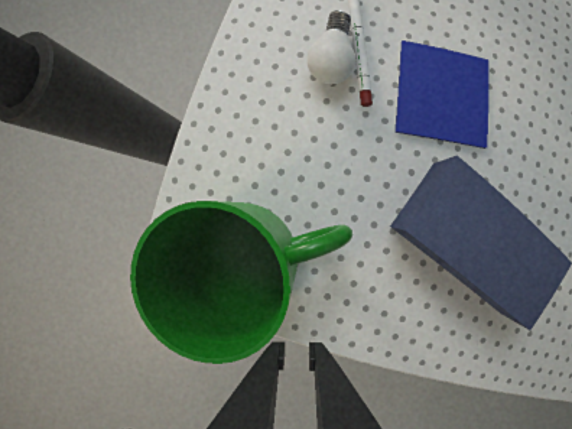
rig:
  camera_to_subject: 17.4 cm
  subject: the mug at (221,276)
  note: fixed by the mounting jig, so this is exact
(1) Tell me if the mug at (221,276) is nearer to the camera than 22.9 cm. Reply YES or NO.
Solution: YES.
